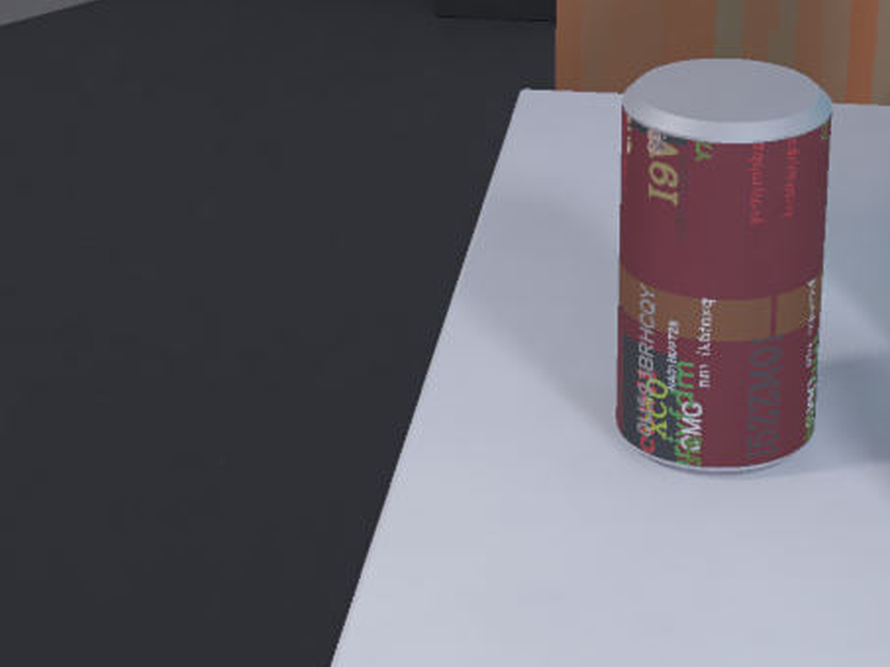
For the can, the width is 2.5 inches.
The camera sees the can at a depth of 31.5 inches.
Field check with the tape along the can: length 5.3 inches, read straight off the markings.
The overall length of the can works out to 5.3 inches.
